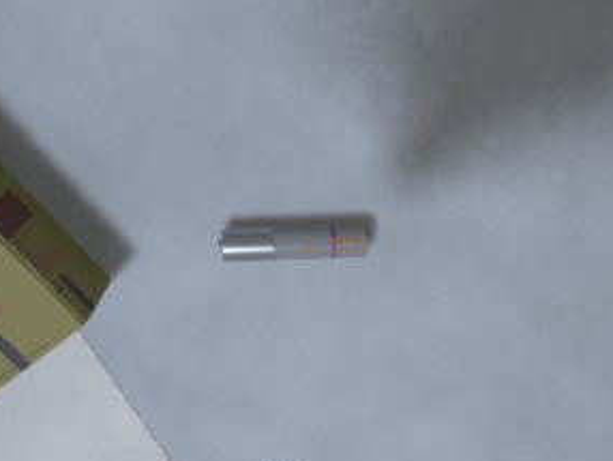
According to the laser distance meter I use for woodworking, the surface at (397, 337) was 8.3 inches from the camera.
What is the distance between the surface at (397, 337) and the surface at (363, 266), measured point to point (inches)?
around 0.9 inches

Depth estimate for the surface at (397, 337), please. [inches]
8.3 inches

